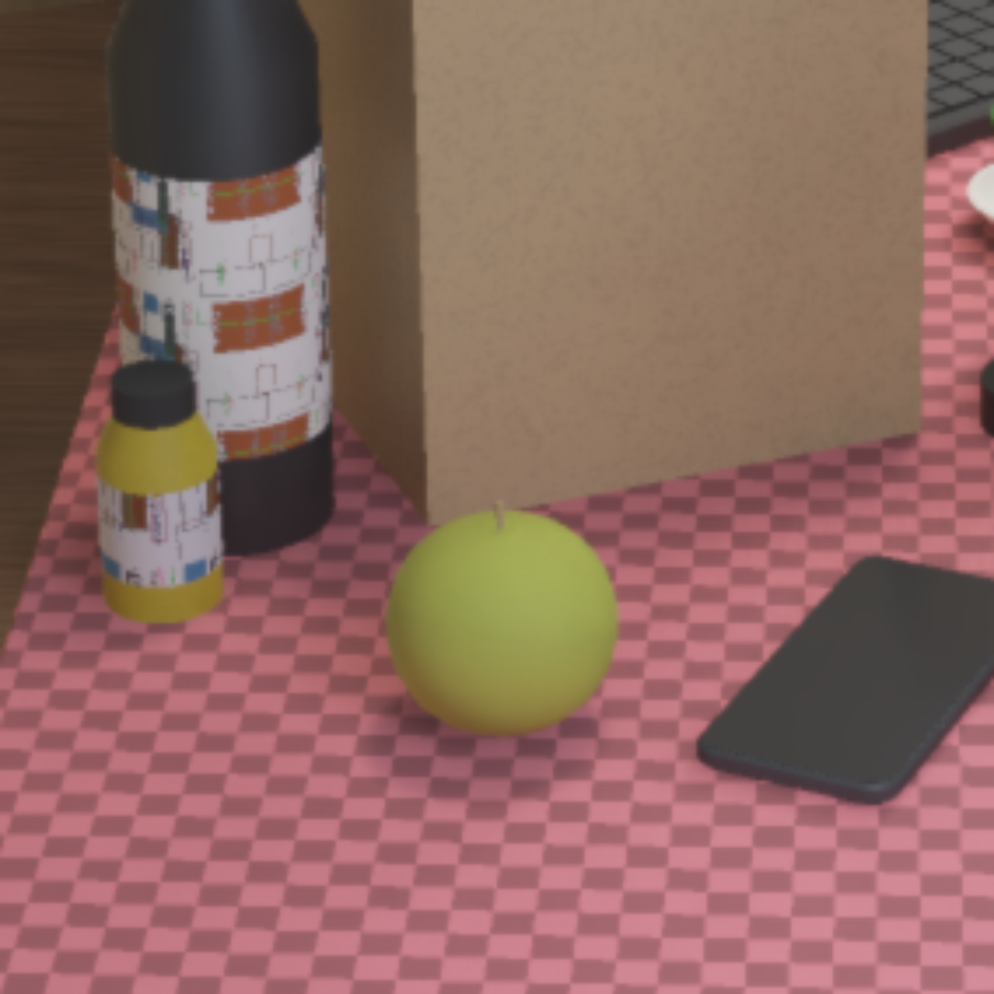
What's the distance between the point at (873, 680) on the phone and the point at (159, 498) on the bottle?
Straight line: 26 centimeters.
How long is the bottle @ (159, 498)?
Estimated 9 centimeters.
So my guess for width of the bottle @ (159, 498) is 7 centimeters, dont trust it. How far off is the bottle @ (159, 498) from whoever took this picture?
About 179 centimeters.
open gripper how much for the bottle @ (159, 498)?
It's about 4 centimeters across.
